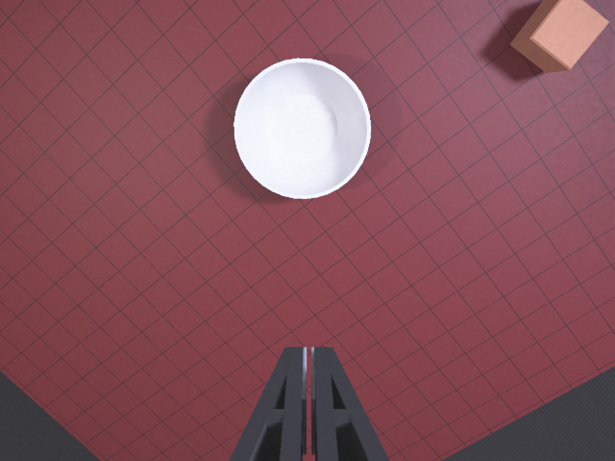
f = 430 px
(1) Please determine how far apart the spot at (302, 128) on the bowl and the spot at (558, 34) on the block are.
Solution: ~21.3 centimeters
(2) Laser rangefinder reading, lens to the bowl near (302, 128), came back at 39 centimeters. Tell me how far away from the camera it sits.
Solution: 39 centimeters
